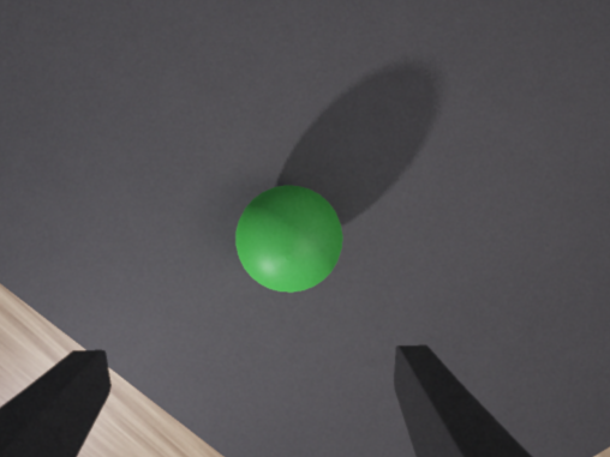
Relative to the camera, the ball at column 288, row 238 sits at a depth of 0.17 m.
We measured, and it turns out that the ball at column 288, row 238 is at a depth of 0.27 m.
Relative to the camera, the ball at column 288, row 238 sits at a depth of 0.27 m.
